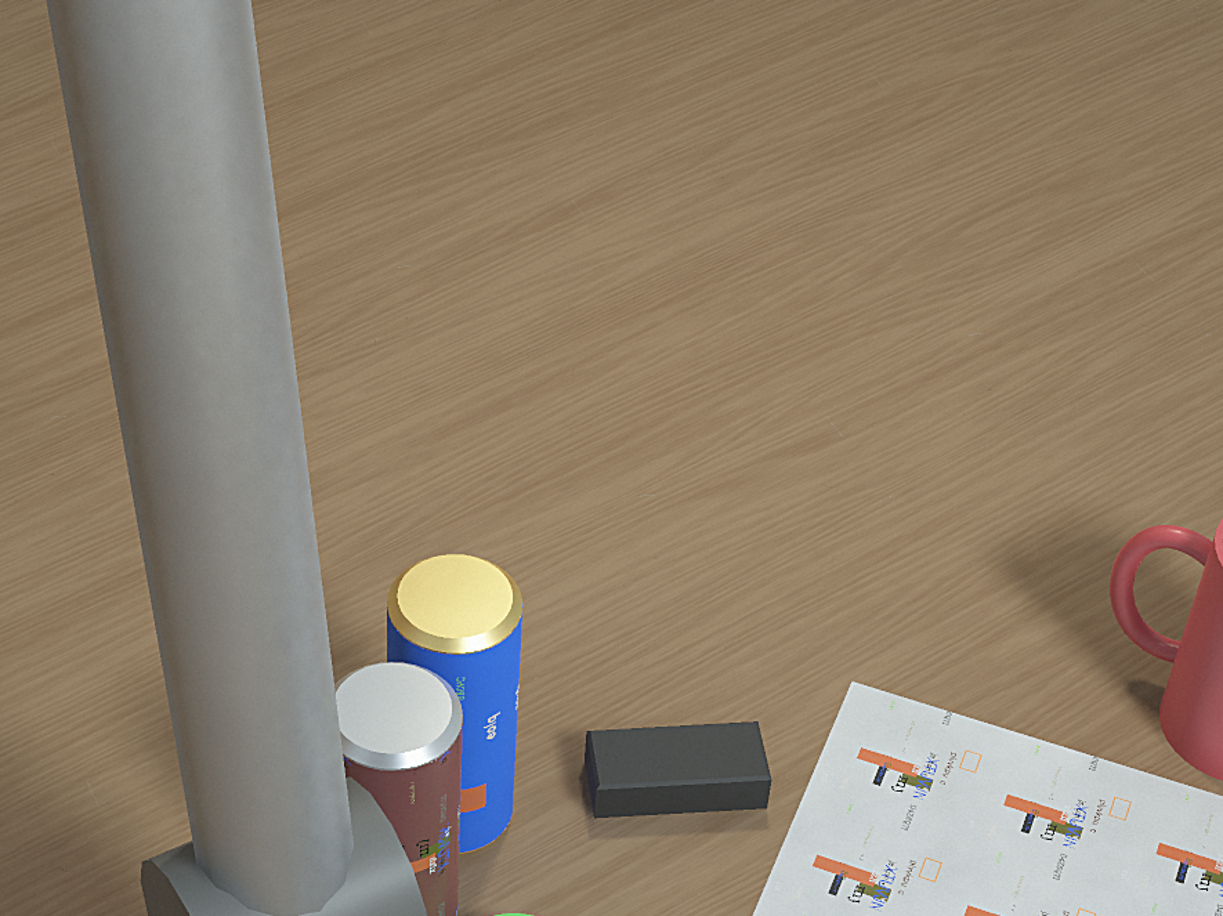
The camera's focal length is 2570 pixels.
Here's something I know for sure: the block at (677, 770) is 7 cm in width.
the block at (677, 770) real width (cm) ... 7
